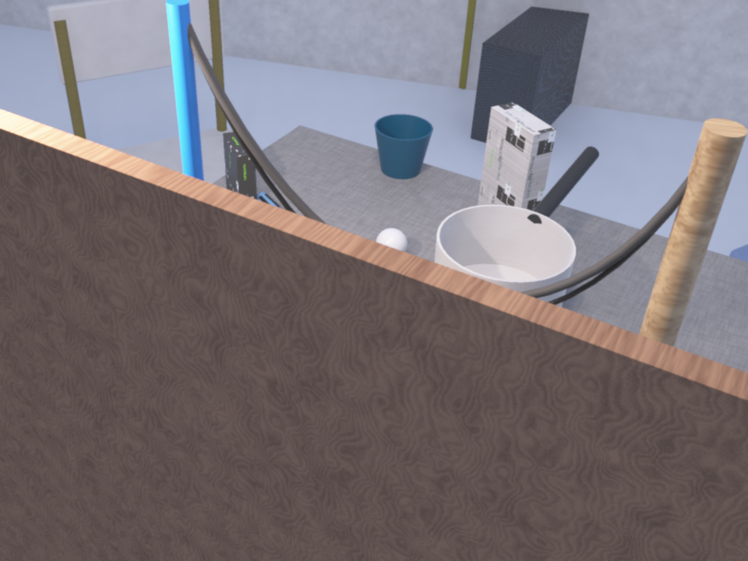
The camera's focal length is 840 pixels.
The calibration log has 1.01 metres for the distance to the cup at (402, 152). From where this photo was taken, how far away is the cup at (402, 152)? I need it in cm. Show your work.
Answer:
Distance from the camera = 101.0 cm, as given
There's nothing to calculate: the depth is 101.0 cm.
